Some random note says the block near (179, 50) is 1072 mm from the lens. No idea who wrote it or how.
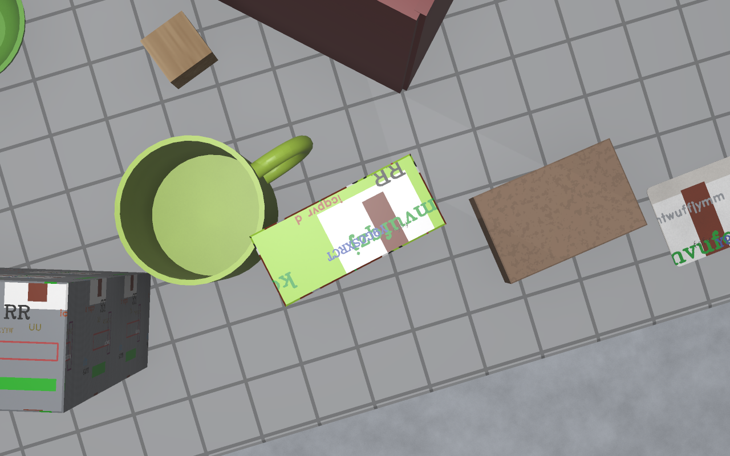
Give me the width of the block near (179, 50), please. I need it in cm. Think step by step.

Depth ≈ 72.2 cm
Edges: (158, 65), (200, 35)
Apparent size = sqrt((200 - 158)^2 + (65 - 35)^2) = 52 px
Focal length ≈ 1180 px
Actual size = depth * apparent size / focal length = 72.2 * 52 / 1180 = 3.2 cm
